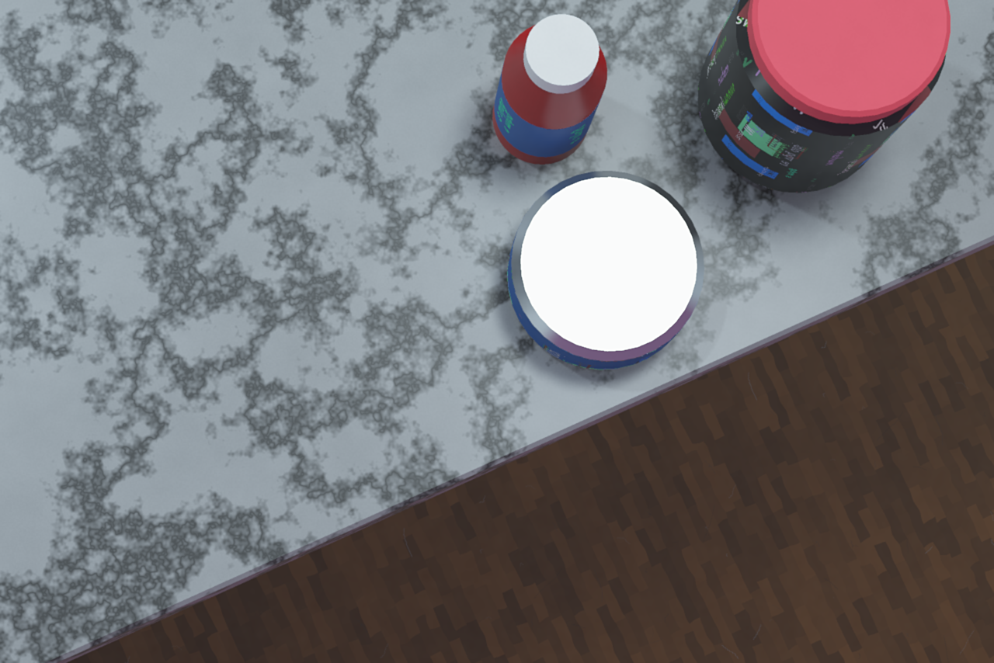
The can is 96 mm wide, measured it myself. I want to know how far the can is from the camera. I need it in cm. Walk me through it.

Physical size ~ 9.6 cm (from the question)
Endpoints: (518, 227), (691, 313)
Size in the image = sqrt((691 - 518)**2 + (313 - 227)**2) = 193 px
Focal length ~ 2270 px
Distance = focal length * physical size / size in the image = 2270 * 9.6 / 193 = 112.9 cm
